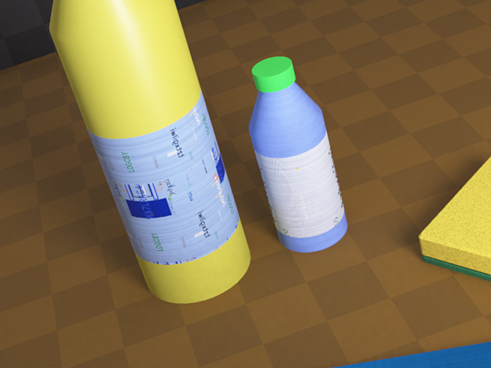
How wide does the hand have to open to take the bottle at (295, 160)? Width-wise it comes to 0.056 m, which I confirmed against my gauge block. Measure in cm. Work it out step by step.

Actual size = 5.6 cm (from the question)
There's nothing to calculate: the width is 5.6 cm.
